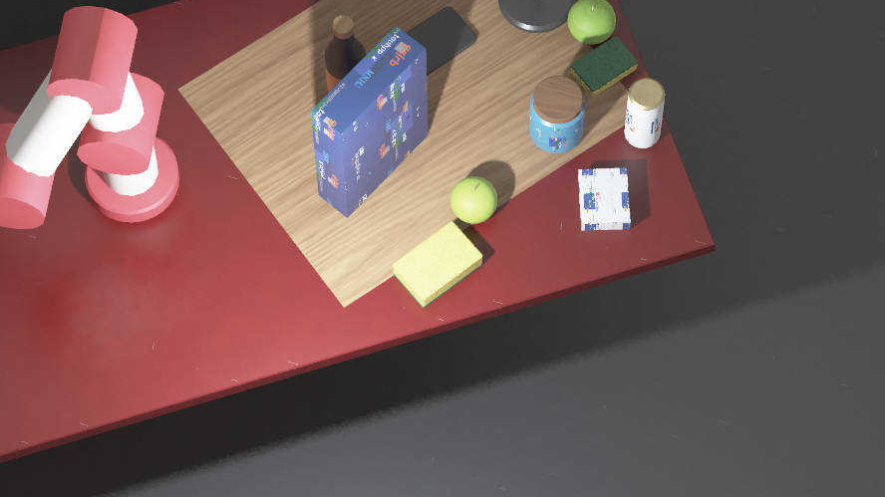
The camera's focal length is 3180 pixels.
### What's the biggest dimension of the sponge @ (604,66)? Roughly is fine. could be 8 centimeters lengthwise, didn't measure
About 9 centimeters

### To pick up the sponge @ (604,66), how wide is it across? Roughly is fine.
About 6 centimeters

